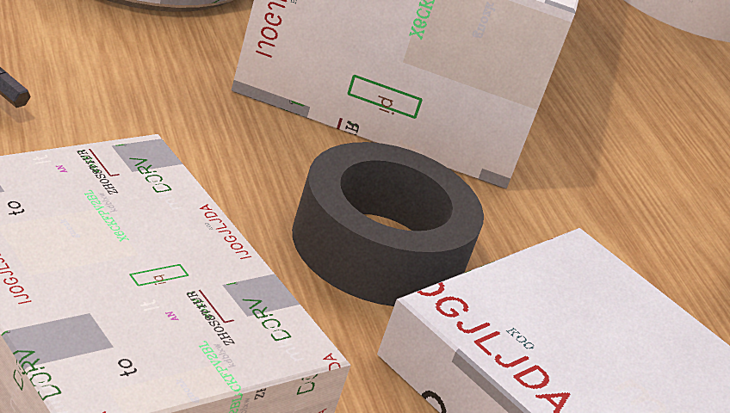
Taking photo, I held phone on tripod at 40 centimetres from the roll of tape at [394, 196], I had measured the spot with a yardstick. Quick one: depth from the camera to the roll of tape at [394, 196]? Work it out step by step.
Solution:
Depth = 40.0 cm (from the question)
So the depth is 40.0 cm.
